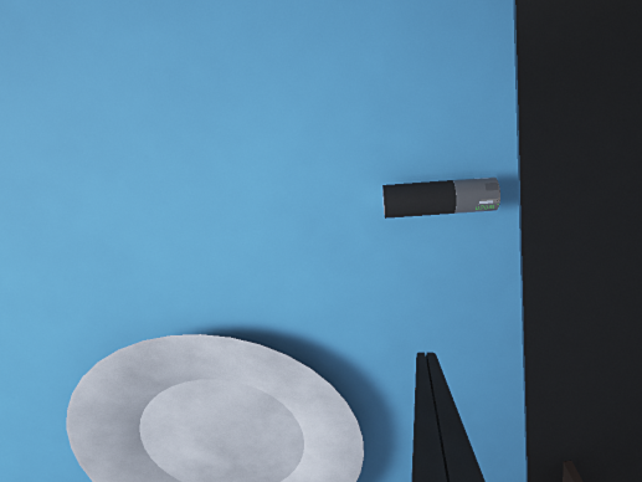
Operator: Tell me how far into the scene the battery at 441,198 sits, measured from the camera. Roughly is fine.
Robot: 21 centimetres.
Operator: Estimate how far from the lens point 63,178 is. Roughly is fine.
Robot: 26 centimetres.
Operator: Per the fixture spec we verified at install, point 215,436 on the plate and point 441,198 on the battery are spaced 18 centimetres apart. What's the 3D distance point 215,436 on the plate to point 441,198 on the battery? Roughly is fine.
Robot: 18 centimetres.
